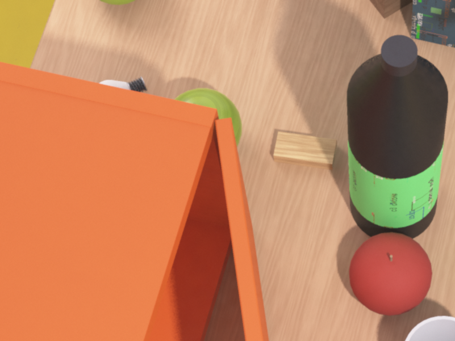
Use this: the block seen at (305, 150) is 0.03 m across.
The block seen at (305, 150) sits 1.43 m from the camera.
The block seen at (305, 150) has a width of 0.03 m.
